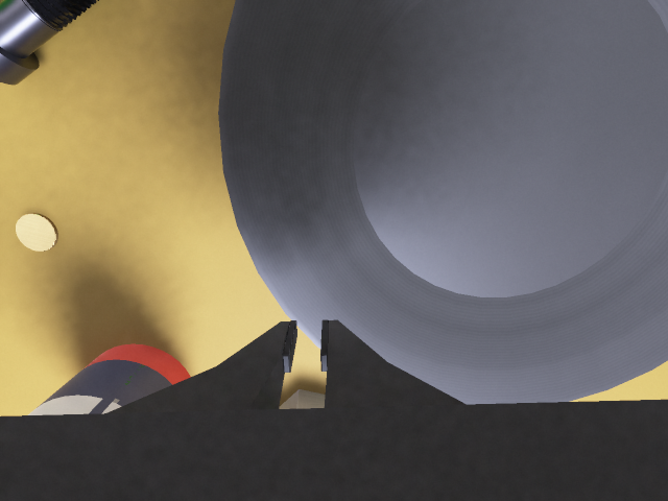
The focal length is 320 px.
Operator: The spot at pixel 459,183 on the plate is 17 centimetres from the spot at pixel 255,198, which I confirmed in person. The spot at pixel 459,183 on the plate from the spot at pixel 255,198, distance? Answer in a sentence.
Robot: In the real scene, the spot at pixel 459,183 on the plate and the spot at pixel 255,198 are separated by 17 centimetres, point to point.
